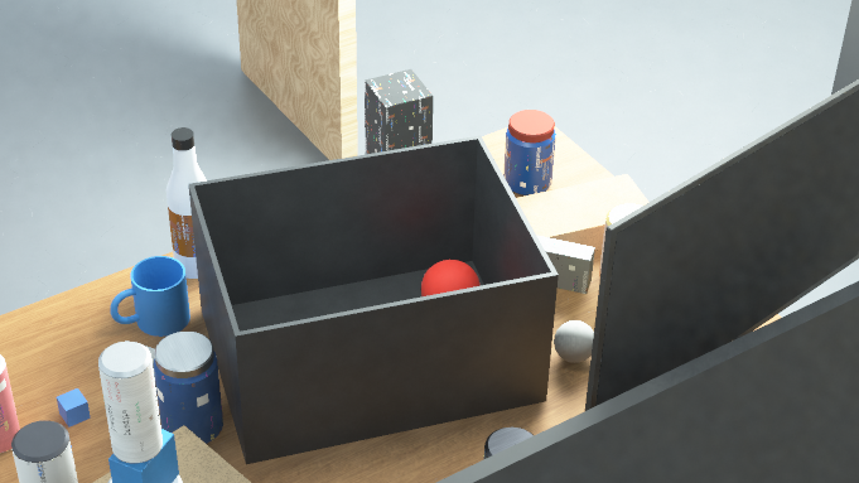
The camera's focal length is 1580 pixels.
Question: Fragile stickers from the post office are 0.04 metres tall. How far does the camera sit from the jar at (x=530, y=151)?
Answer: About 2.34 metres.

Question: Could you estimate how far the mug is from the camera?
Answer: The camera is 2.1 metres from the mug.

